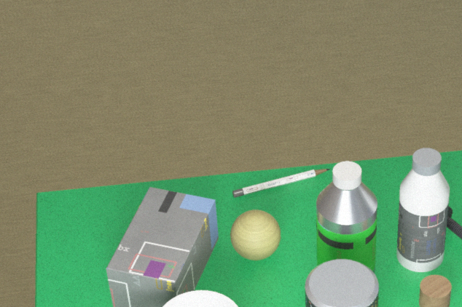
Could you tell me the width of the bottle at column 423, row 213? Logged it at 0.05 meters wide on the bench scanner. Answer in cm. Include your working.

True size ≈ 5.0 cm (your figure)
There's nothing to calculate: the width is 5.0 cm.
